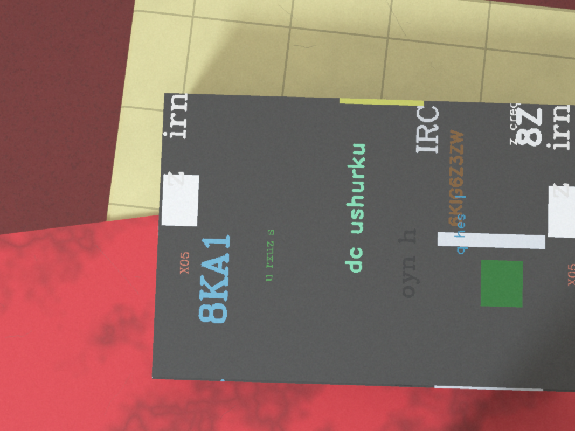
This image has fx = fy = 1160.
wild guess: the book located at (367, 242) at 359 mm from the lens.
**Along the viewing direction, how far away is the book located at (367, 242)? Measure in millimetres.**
507

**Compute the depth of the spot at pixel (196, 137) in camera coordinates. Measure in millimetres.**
513

